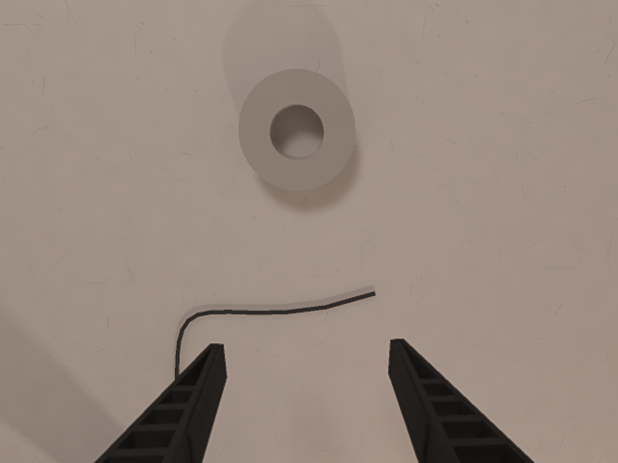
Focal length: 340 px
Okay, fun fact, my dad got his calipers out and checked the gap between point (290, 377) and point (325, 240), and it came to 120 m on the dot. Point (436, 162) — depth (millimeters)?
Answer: 223 millimeters
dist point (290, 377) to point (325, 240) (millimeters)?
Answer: That 120 m doesn't fit this picture. I'd estimate 123 millimeters.
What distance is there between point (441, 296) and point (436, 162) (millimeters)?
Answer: 100 millimeters
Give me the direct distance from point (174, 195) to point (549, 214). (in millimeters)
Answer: 257 millimeters
